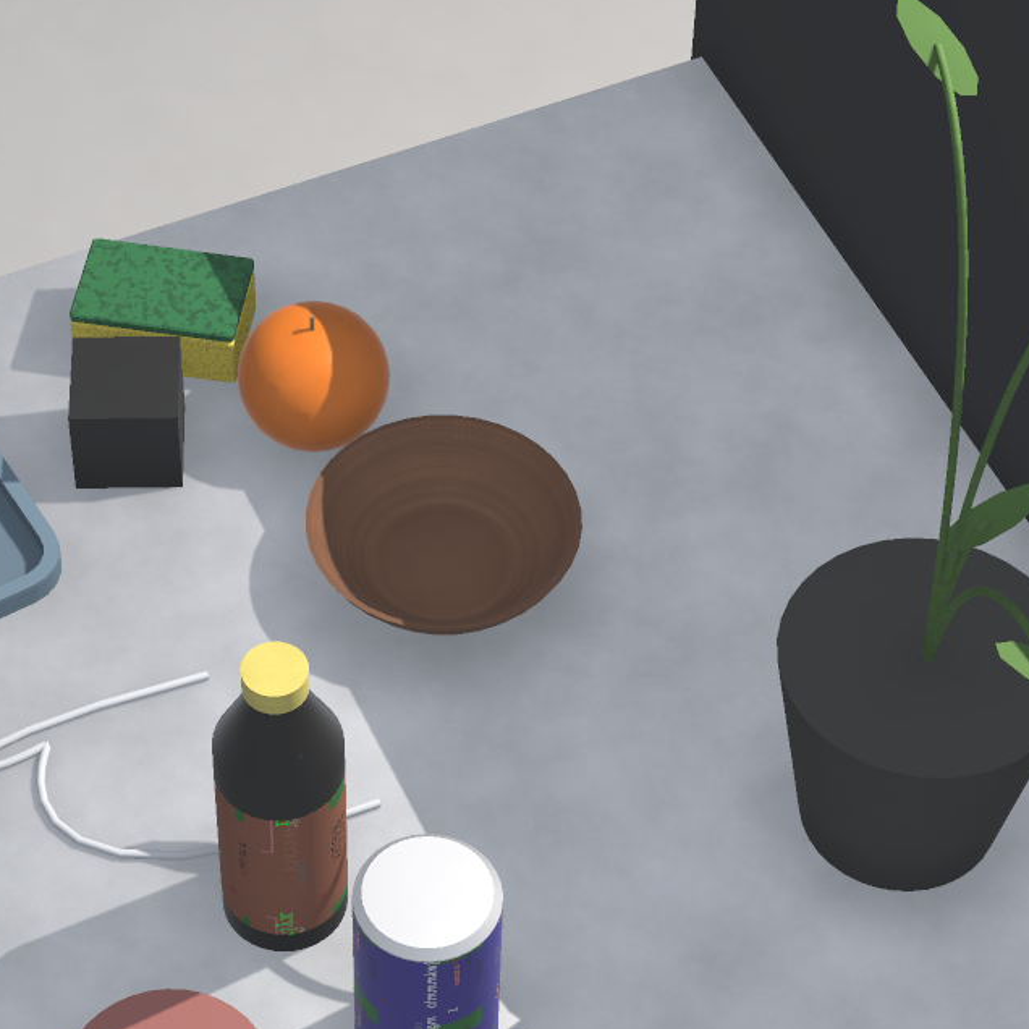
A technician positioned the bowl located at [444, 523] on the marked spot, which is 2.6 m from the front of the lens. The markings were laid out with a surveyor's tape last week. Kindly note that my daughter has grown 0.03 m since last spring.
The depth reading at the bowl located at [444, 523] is 2.6 m.
